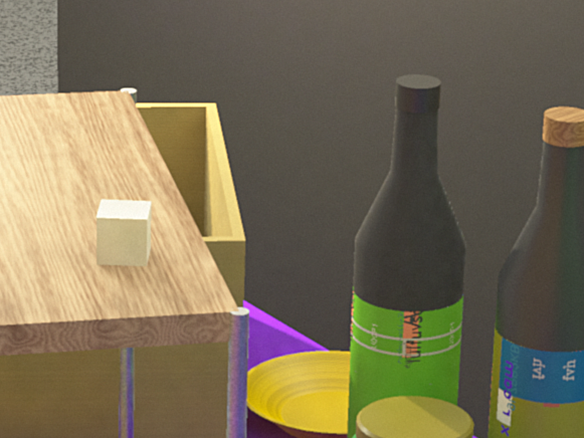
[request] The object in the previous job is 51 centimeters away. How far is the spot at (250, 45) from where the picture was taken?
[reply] Around 260 centimeters.
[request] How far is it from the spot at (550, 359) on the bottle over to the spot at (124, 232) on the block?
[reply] roughly 39 centimeters
